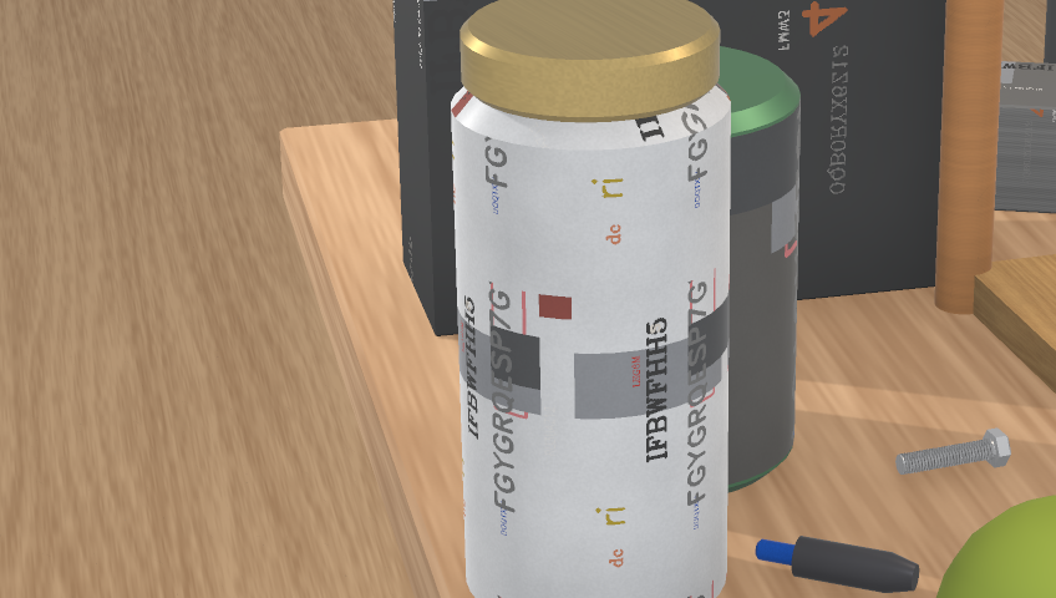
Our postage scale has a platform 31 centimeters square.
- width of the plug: 1 centimeter.
